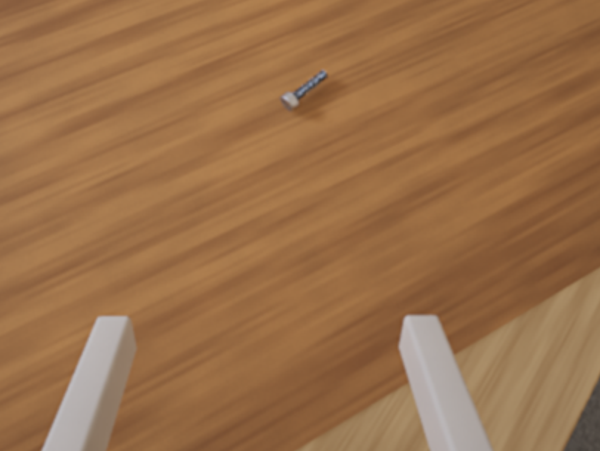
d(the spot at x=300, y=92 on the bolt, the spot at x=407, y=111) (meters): 0.055
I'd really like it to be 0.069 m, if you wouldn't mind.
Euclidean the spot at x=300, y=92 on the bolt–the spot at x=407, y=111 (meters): 0.055
